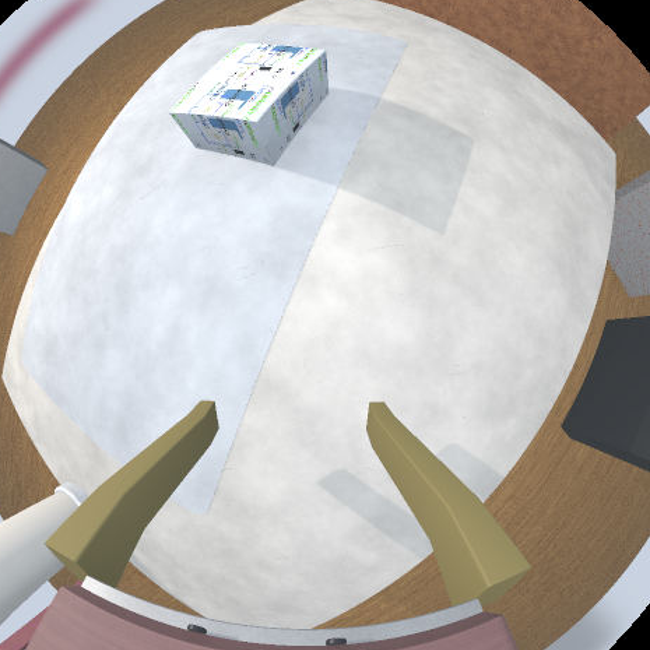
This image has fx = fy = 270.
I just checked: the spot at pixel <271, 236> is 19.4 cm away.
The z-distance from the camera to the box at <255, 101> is 14.3 cm.
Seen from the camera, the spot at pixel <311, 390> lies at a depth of 18.6 cm.
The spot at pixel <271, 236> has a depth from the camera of 19.4 cm.
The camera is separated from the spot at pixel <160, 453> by 9.5 cm.
